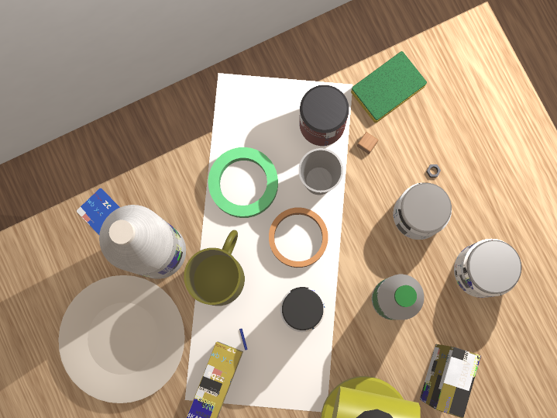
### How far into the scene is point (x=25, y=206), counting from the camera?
221 cm

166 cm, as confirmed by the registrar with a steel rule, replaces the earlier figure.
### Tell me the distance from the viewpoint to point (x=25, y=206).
166 cm

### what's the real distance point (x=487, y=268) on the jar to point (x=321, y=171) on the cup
23 cm

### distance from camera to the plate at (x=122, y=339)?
106 cm

